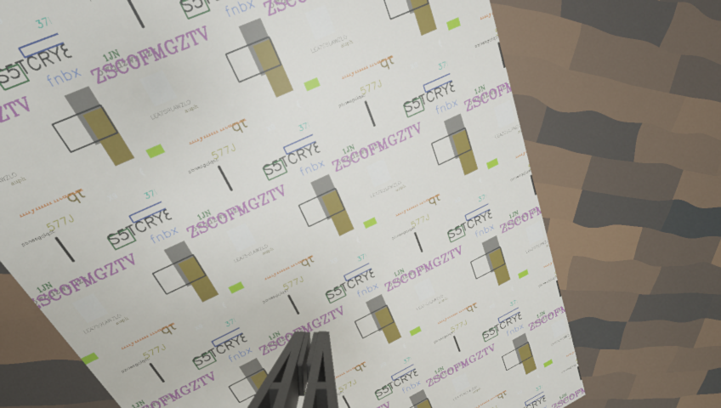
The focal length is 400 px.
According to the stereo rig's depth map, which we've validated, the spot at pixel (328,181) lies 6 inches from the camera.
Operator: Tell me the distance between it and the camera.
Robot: 6 inches
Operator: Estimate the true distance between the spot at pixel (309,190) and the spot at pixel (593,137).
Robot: about 5.1 inches
